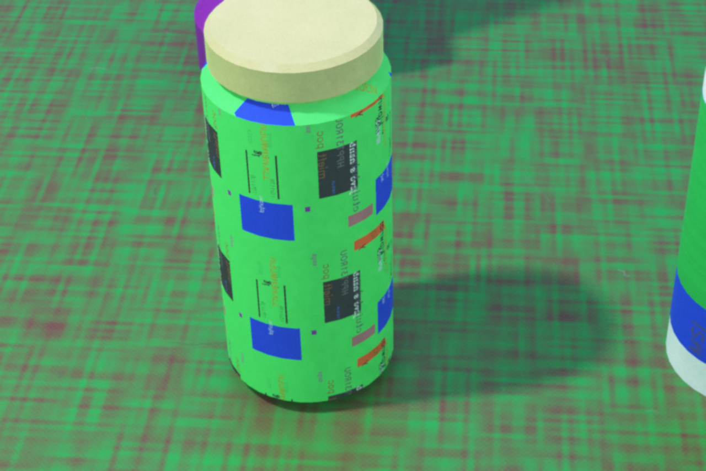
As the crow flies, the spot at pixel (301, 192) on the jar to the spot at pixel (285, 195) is 6 millimeters.
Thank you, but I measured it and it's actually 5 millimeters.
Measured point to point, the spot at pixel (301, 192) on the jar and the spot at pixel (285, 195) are 5 millimeters apart.
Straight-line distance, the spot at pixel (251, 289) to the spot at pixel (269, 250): 20 millimeters.
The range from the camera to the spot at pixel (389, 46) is 667 millimeters.
